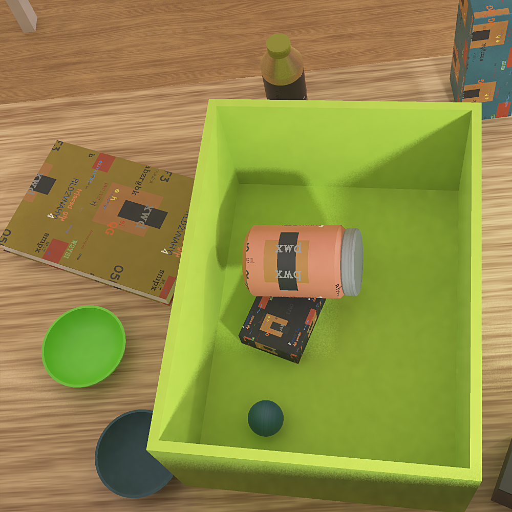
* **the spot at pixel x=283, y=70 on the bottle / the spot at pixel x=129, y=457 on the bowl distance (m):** 0.505
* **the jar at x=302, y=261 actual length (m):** 0.133
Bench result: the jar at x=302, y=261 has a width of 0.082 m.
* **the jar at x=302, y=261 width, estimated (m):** 0.082
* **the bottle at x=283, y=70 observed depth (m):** 1.052
